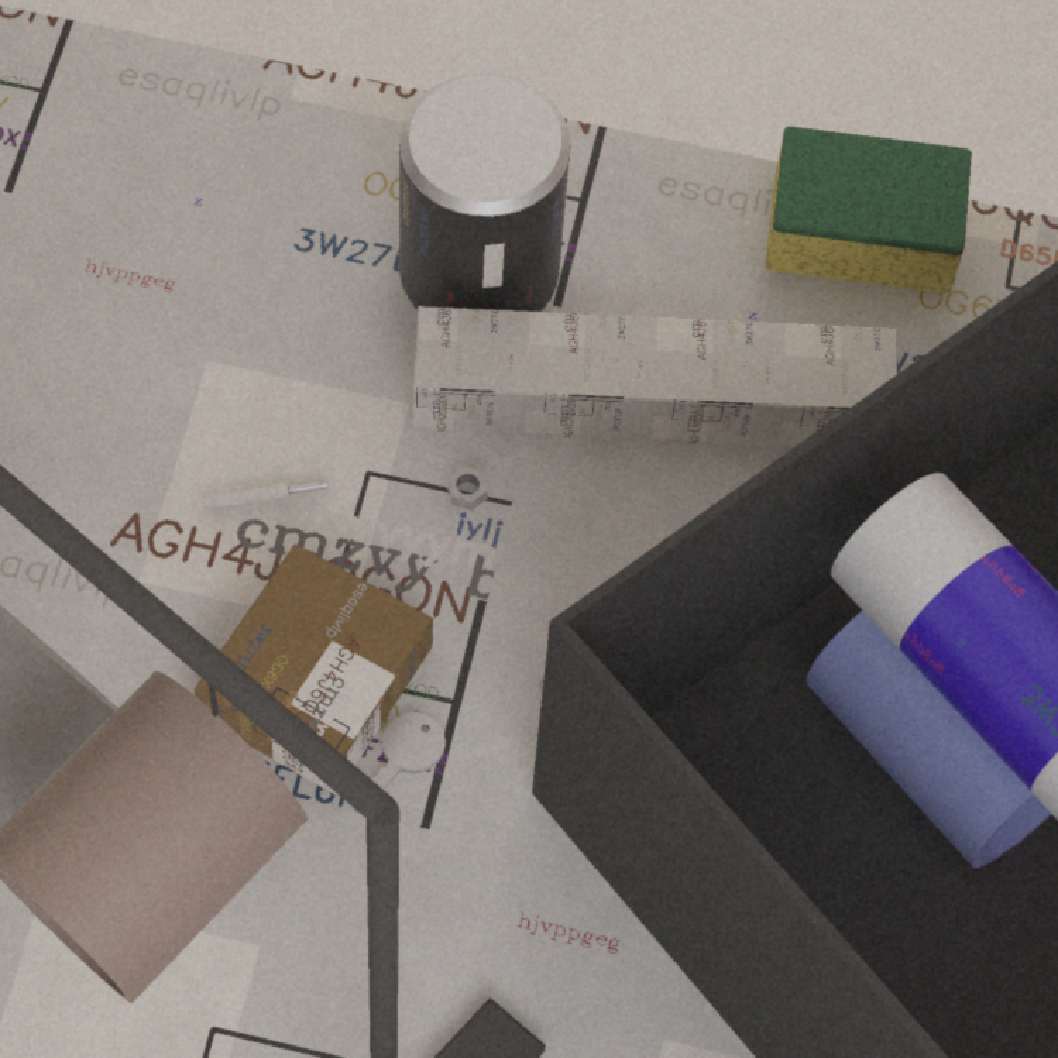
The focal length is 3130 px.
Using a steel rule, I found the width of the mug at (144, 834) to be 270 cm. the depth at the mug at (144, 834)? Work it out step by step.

270 cm can't be right, so I'll go by the picture.
True size ≈ 8.1 cm
Edge pixels: (51, 929), (240, 738)
Apparent size = √((240 − 51)² + (929 − 738)²) = 269 px
Depth = focal length × true size ÷ apparent size = 3130 × 8.1 ÷ 269 = 94.2 cm
